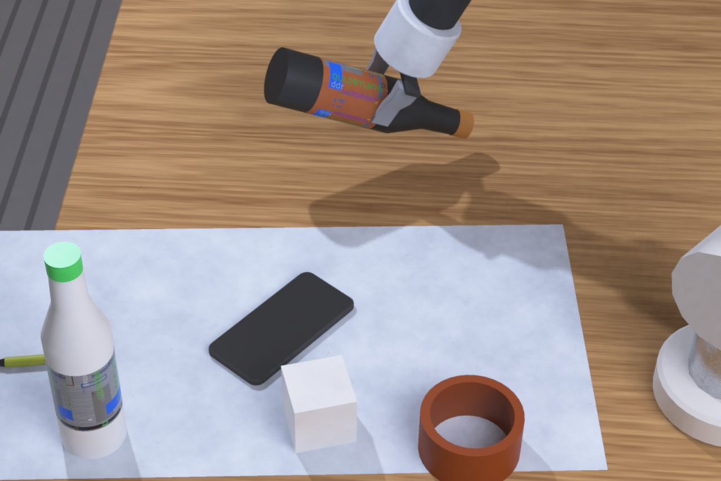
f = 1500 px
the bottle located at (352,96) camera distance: 1.56m.
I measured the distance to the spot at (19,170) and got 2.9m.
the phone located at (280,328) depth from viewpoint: 1.45m.
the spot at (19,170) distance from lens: 2.9m.
